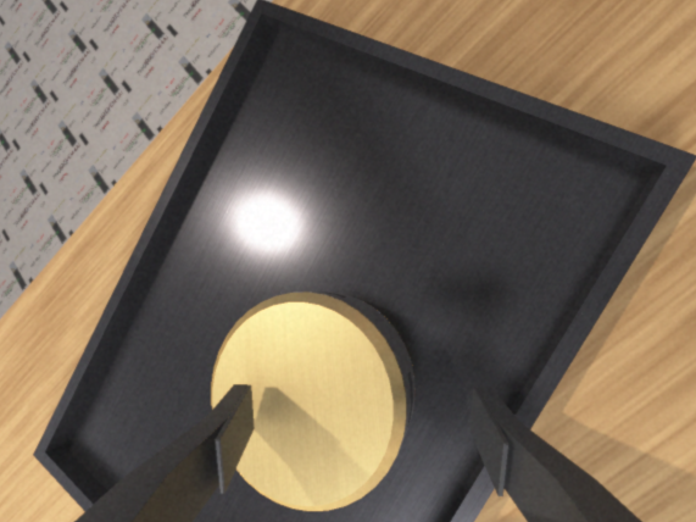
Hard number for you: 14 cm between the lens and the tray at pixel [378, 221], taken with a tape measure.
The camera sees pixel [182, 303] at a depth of 16.7 cm.
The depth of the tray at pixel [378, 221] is 14 cm.
